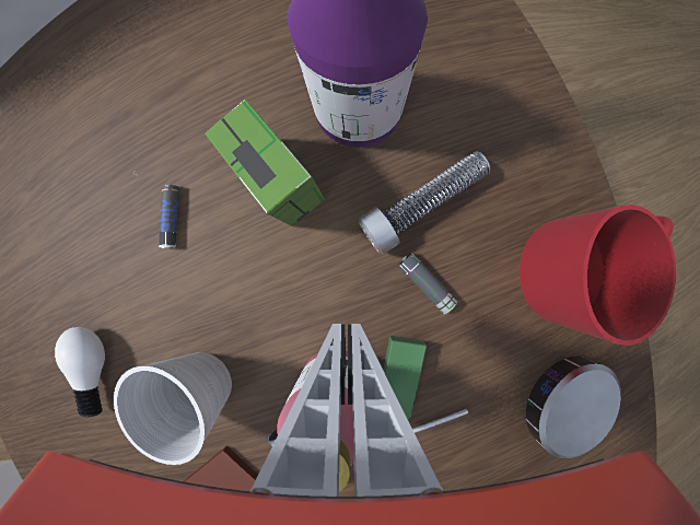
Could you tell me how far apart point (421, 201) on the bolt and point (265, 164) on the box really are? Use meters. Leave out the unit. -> 0.11
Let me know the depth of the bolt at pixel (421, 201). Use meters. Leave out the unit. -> 0.243
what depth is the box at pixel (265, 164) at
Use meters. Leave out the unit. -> 0.192
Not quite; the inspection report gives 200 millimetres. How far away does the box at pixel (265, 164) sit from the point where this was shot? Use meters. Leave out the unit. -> 0.2
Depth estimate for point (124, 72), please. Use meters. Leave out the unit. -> 0.284
